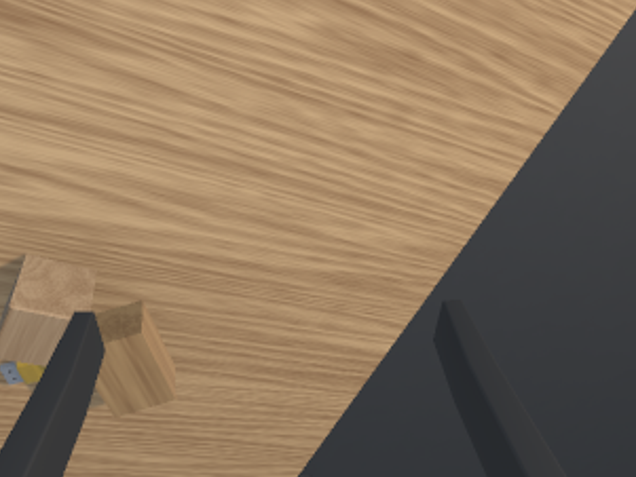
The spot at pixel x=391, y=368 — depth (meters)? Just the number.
1.61
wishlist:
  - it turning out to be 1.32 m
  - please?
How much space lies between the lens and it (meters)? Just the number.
1.61
